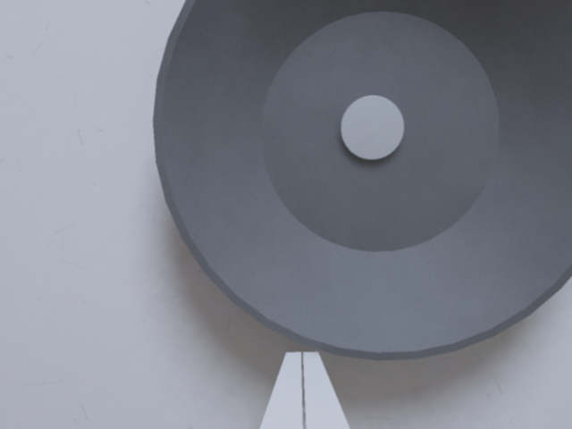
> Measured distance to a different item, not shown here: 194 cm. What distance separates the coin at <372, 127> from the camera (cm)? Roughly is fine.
17 cm
